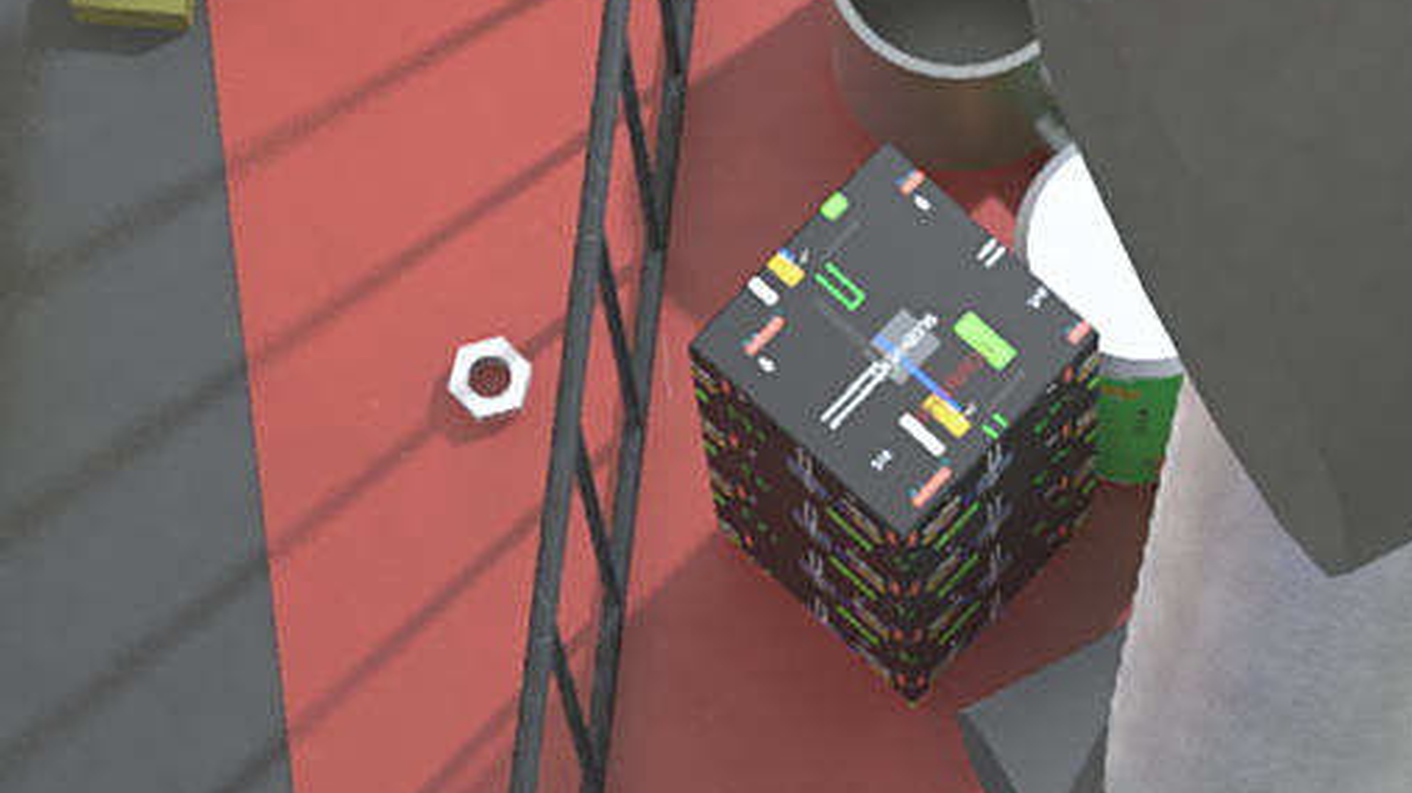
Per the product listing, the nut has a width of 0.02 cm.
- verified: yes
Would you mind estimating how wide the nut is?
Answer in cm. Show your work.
0.02 cm can't be right, so I'll go by the picture.
Depth ≈ 194.3 cm
Opposite edges: (461, 352), (520, 411)
Span in pixels = sqrt((520 - 461)^2 + (411 - 352)^2) = 83 px
Focal length ≈ 7350 px
Actual span = depth * span in pixels / focal length = 194.3 * 83 / 7350 = 2.2 cm
